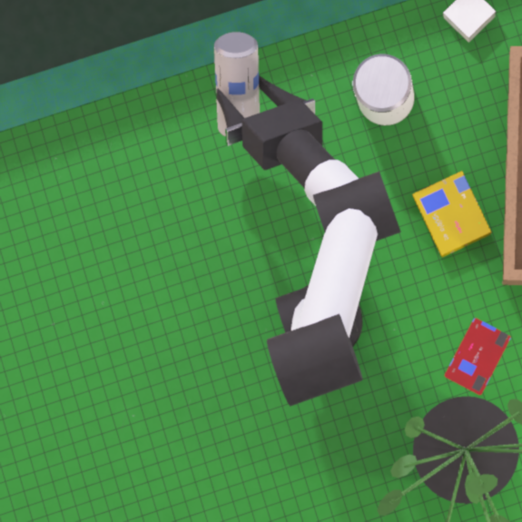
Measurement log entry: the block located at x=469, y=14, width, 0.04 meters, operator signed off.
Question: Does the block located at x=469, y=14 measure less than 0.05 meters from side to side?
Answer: yes

